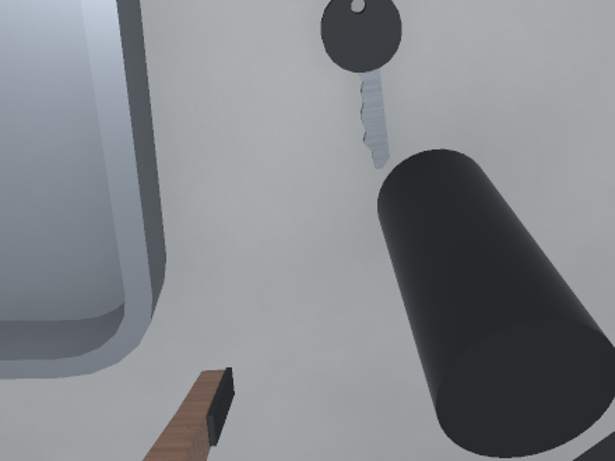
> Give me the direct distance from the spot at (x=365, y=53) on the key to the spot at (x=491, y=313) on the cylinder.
0.084 metres.
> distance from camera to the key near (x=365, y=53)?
0.156 metres.
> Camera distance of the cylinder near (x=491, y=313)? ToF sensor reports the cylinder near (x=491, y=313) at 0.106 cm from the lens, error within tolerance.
Roughly 0.106 metres. The 0.106 cm figure must have the wrong number or unit.
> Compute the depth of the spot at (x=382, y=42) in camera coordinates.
0.155 metres.
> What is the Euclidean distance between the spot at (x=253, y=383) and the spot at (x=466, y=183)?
0.117 metres.
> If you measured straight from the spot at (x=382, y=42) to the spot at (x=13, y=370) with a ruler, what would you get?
0.149 metres.
